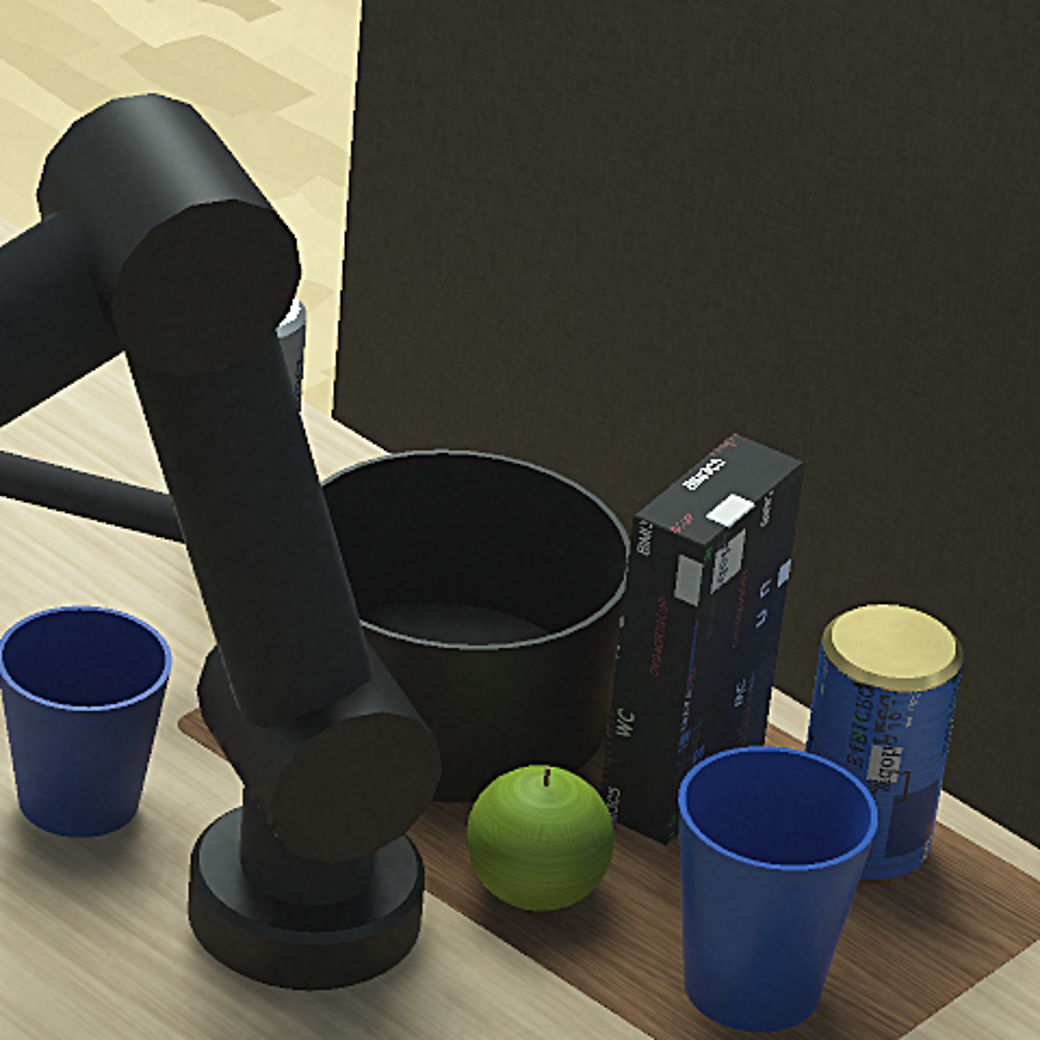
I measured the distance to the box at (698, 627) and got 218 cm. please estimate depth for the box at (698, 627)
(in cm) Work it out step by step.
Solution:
Depth = 218.0 cm (given)
So the depth is 218.0 cm.
